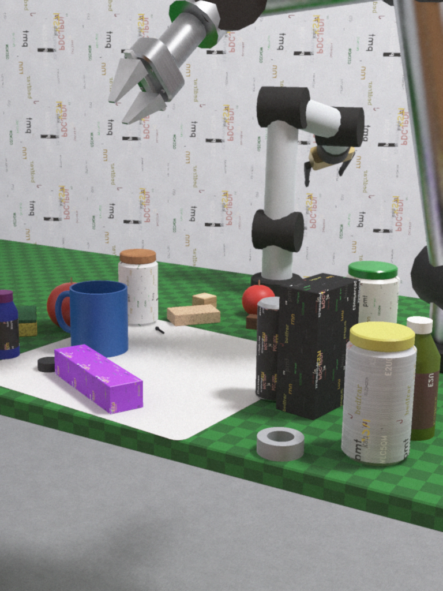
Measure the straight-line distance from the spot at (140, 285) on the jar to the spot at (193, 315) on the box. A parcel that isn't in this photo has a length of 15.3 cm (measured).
10.7 cm
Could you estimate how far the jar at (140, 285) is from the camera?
150.6 cm
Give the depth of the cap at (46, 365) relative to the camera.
129.3 cm
